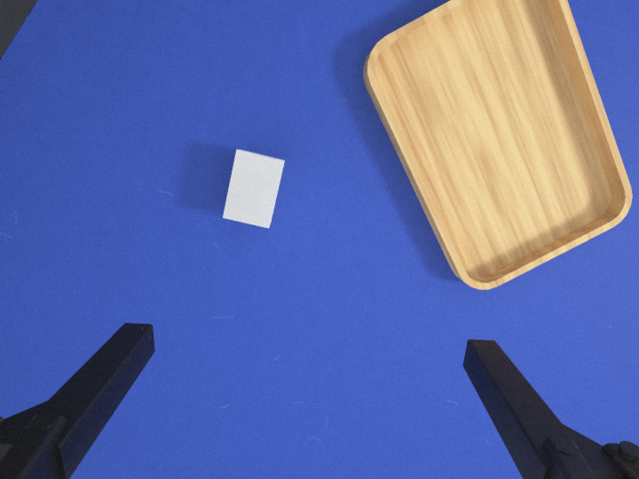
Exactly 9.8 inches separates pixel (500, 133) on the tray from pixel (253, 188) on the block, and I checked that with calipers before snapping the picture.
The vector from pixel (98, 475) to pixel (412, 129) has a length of 20.1 inches.
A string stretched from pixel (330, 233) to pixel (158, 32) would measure 9.7 inches.
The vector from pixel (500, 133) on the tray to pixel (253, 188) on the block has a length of 9.8 inches.
